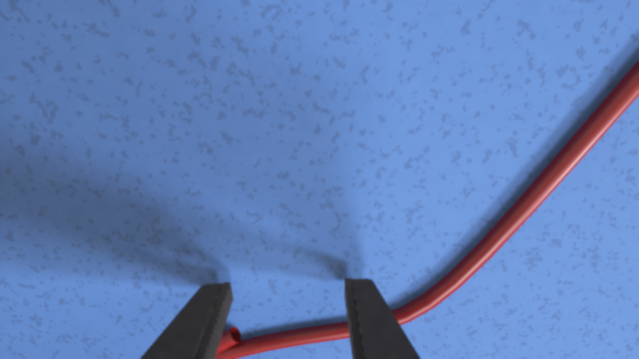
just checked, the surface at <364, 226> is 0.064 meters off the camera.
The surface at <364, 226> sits 0.064 meters from the camera.
